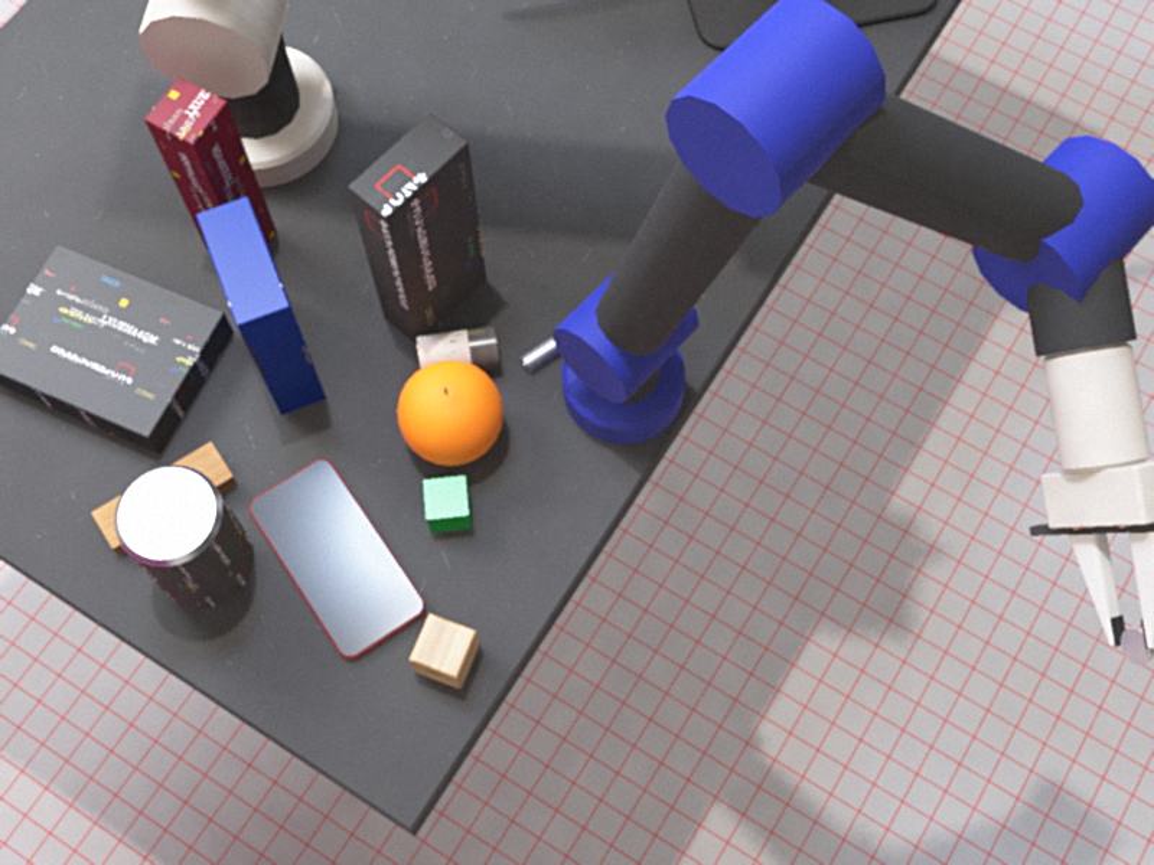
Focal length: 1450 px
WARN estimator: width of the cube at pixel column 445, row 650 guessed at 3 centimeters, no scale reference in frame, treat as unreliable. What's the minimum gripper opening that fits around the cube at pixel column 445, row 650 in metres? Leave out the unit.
0.04
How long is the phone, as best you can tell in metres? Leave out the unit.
0.148
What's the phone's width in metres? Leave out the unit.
0.071
